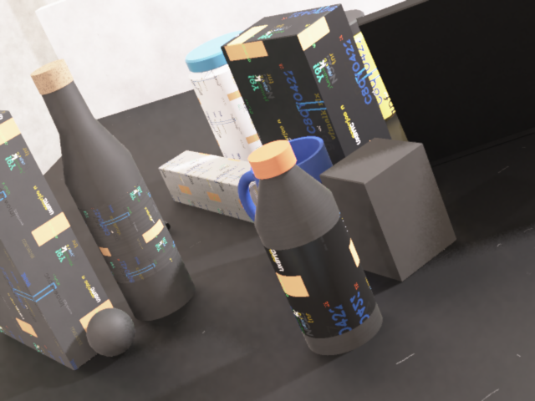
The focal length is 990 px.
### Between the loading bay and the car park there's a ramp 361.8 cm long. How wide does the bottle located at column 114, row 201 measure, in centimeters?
Approx. 6 cm

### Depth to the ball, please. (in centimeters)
Approx. 80 cm

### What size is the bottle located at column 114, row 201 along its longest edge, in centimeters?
Approx. 23.5 cm

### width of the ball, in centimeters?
Approx. 3.9 cm

